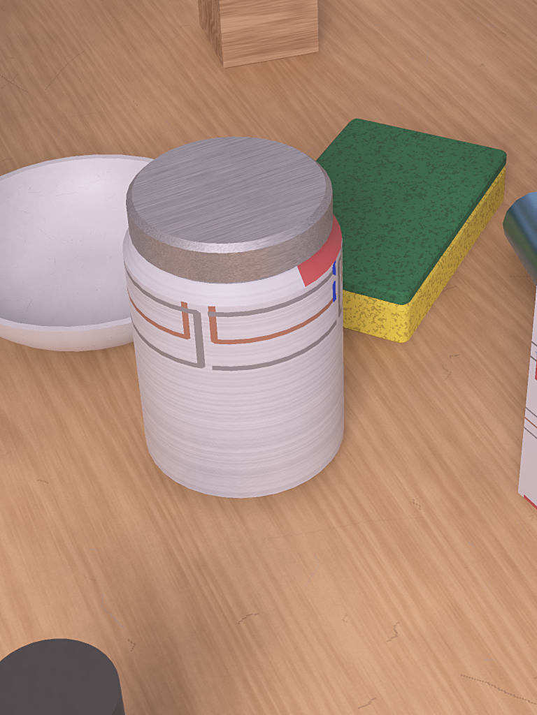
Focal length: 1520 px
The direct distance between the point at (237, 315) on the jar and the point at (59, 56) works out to 35.4 centimetres.
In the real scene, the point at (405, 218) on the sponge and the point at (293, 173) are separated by 13.2 centimetres, point to point.
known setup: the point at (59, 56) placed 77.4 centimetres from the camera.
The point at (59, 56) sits 77.4 centimetres from the camera.
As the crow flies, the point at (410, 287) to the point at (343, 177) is 8.1 centimetres.
